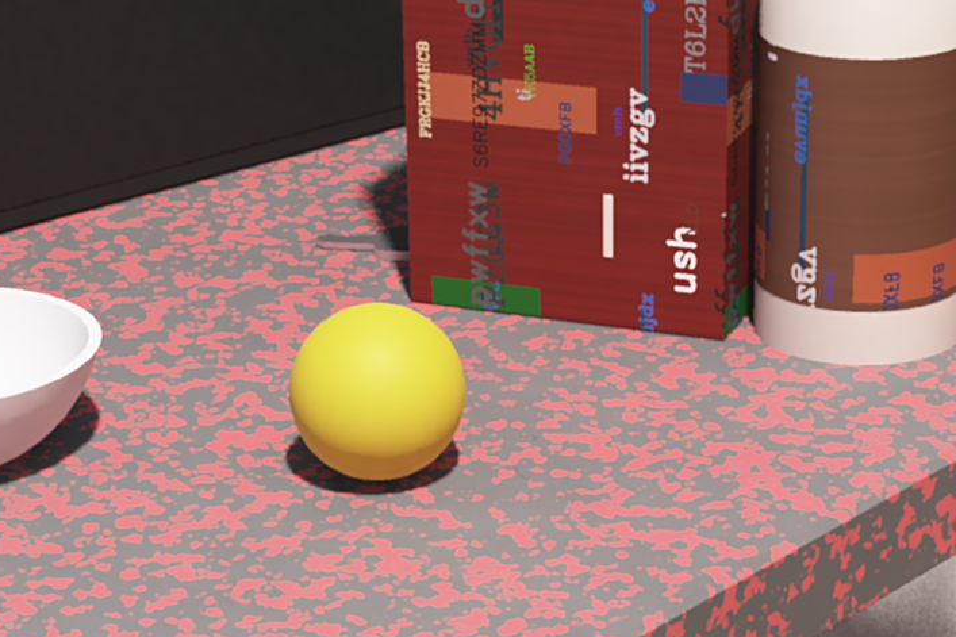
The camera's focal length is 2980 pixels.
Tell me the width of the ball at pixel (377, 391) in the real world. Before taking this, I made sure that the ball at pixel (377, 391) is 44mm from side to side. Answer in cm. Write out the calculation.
Physical span = 4.4 cm (as stated)
Answer: 4.4 cm
